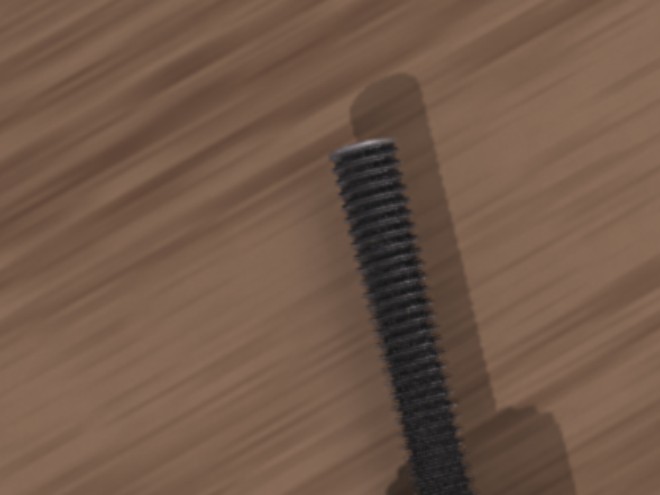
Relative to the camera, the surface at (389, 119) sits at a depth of 60.7 centimeters.
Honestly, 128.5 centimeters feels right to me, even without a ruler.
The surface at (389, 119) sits 60.7 centimeters from the camera.
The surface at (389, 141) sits 58.3 centimeters from the camera.
